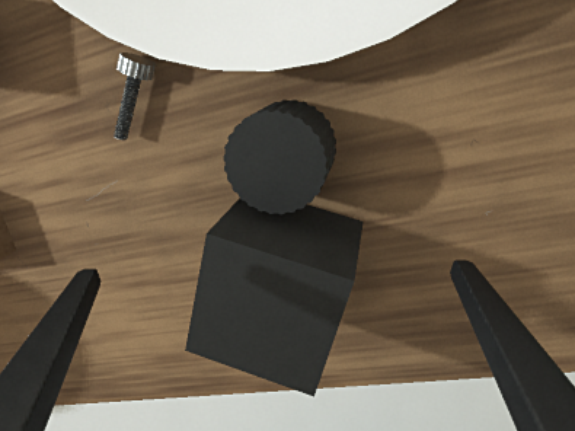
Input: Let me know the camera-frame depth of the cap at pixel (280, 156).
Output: 15.7 centimetres
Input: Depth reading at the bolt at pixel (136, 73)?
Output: 17.5 centimetres
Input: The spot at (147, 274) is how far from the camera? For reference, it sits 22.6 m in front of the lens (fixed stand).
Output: It looks closer to 22.6 centimetres, so I'd double-check that 22.6 m.
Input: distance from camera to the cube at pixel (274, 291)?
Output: 15.3 centimetres
